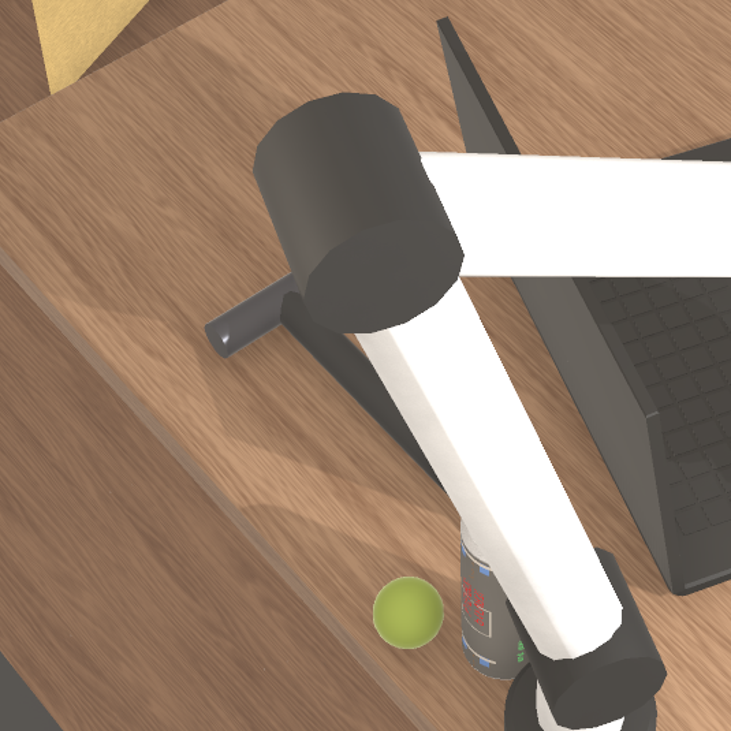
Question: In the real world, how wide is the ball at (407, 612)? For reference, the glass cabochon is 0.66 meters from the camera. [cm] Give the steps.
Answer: Distance ≈ 137.9 cm
Edges: (373, 612), (443, 612)
Apparent span = 443 - 373 = 70 px
Focal length ≈ 2310 px
Physical span = distance * apparent span / focal length = 137.9 * 70 / 2310 = 4.2 cm
